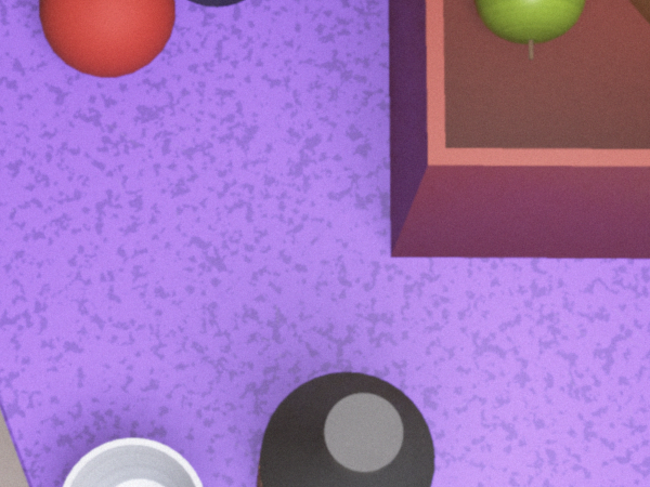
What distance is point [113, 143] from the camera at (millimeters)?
1125
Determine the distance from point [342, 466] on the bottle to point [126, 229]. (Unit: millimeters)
347
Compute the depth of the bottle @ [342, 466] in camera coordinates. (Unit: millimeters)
802
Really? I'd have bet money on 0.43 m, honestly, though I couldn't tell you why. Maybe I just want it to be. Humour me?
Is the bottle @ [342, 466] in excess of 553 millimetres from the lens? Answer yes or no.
Yes
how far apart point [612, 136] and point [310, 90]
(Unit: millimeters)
164
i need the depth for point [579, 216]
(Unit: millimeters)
1015
